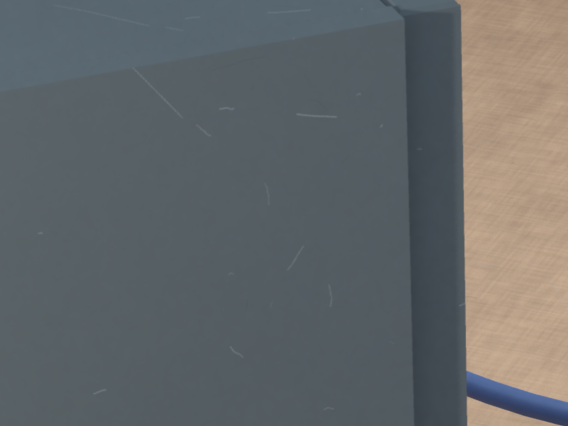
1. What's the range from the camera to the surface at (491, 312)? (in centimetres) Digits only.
157.4
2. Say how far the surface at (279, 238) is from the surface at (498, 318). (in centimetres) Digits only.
89.9
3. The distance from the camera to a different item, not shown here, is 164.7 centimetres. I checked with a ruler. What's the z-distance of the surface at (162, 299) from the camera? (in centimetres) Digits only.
67.2
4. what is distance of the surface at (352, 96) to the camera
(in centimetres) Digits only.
66.8
